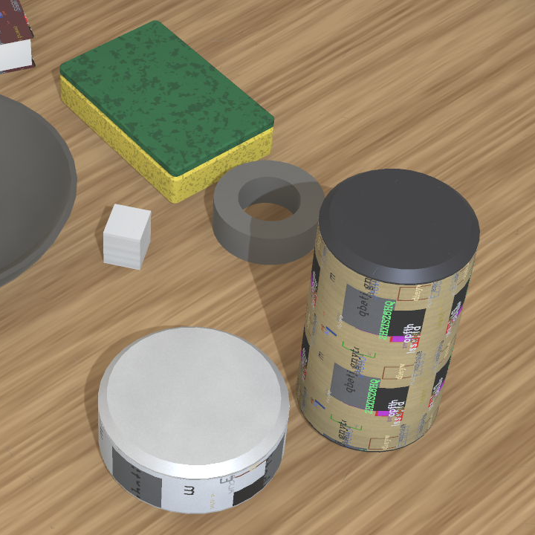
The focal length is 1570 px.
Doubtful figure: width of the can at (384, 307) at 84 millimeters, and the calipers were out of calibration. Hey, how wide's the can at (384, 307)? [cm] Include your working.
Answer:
Distance ≈ 66.4 cm
Endpoints: (308, 299), (459, 321)
Size in the image = sqrt((459 - 308)^2 + (321 - 299)^2) = 153 px
True size = distance * size in the image / focal length = 66.4 * 153 / 1570 = 6.5 cm
